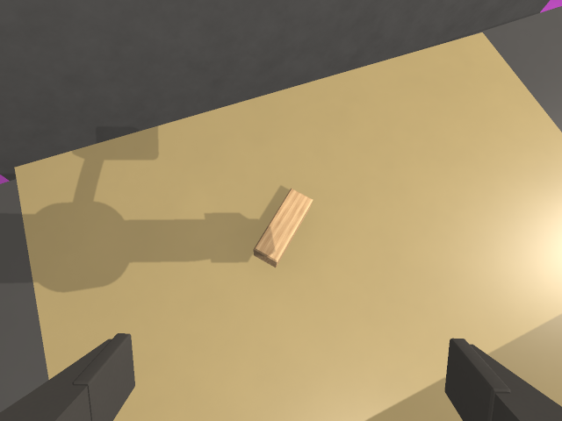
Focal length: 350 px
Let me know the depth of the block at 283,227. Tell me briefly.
It's 12.3 inches away.
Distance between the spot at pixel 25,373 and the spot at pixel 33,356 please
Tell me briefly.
About 0.5 inches.
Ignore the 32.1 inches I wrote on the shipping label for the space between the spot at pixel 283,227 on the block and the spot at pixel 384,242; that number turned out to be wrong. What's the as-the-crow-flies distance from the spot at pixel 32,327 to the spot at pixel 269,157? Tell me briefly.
Straight line: 10.2 inches.
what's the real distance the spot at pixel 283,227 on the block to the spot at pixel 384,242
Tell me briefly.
Around 4 inches, point to point.
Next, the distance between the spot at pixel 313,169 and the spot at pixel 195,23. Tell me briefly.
approx 19.7 inches
